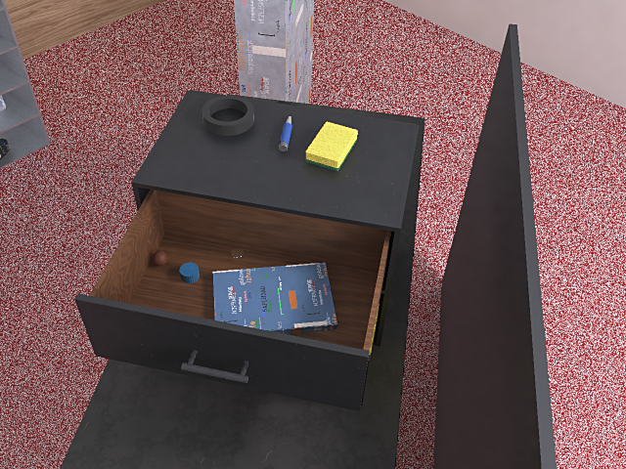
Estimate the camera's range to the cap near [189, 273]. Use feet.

Approximately 4 ft.

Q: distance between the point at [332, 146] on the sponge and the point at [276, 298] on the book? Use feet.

Approximately 1 ft.

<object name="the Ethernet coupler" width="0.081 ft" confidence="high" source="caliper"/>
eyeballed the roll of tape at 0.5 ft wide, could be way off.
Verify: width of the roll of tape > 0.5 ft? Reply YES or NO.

NO.

